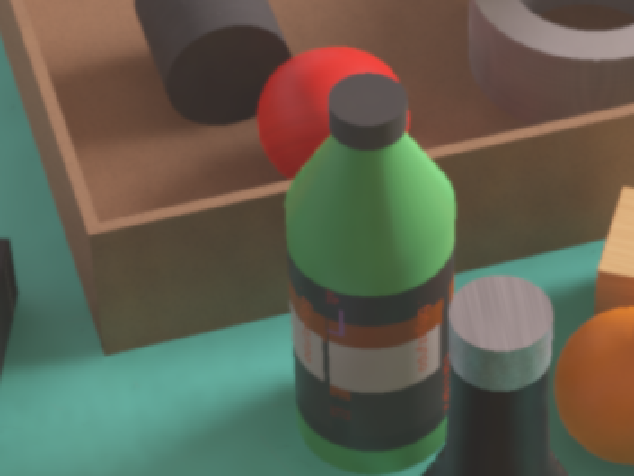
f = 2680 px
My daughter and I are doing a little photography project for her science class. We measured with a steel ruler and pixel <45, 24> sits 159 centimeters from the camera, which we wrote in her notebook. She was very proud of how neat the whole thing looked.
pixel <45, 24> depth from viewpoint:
159 centimeters.
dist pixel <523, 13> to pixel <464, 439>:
58 centimeters.
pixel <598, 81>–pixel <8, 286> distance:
34 centimeters.
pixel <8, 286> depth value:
141 centimeters.
